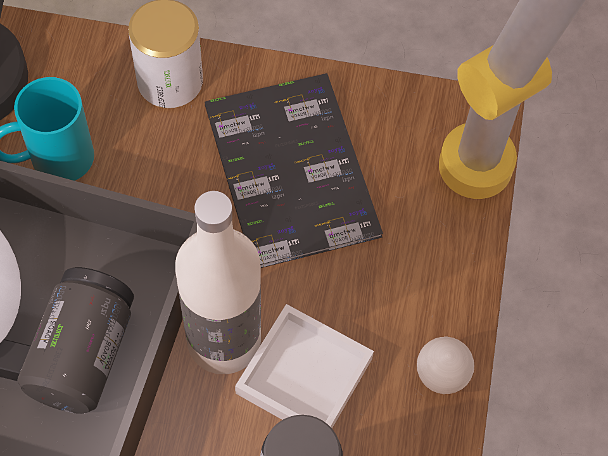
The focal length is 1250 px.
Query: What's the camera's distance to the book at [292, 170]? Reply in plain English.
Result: Depth: 1360 millimeters.
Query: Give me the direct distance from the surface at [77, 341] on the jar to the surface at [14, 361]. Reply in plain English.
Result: My estimate is 83 millimeters.
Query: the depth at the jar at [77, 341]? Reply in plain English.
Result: Around 1191 millimeters.
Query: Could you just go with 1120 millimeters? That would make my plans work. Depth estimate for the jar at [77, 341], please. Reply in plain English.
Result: It's roughly 1191 millimeters from the lens.
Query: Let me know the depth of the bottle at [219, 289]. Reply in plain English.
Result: Around 1088 millimeters.
